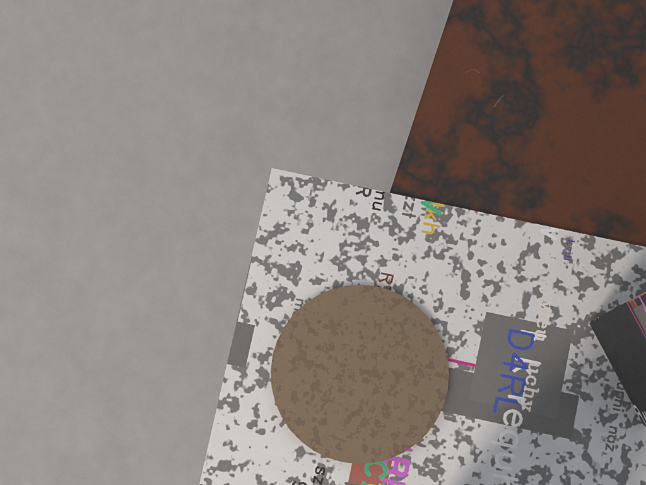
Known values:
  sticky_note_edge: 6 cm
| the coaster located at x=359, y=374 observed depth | 64 cm |
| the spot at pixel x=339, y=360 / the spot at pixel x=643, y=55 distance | 22 cm |
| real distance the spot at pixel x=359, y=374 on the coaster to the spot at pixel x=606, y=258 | 14 cm |
